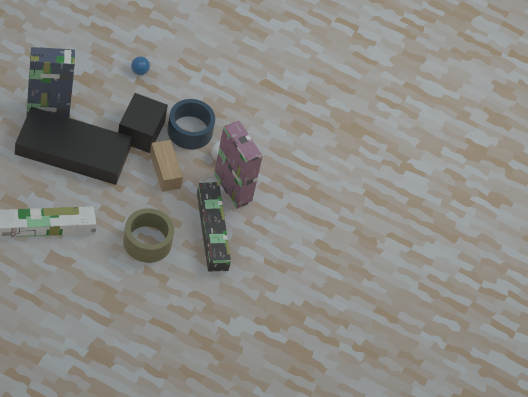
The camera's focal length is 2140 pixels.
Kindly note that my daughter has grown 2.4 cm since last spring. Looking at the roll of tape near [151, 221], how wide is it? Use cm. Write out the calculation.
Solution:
Distance ≈ 426.0 cm
Edges: (124, 231), (172, 239)
Size in the image = √((172 - 124)² + (239 - 231)²) = 49 px
Real size = distance · size in the image / focal length = 426.0 · 49 / 2140 = 9.8 cm
